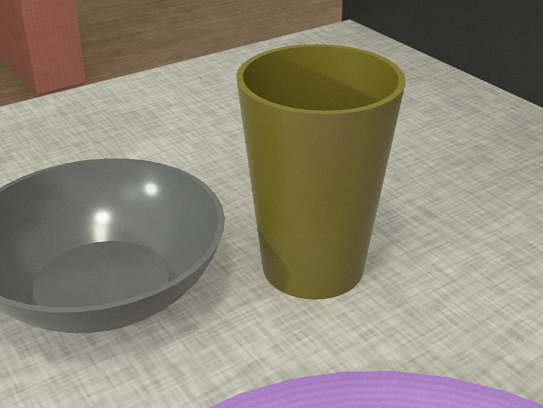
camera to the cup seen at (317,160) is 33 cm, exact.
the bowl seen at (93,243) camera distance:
42 cm
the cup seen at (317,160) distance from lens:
33 cm
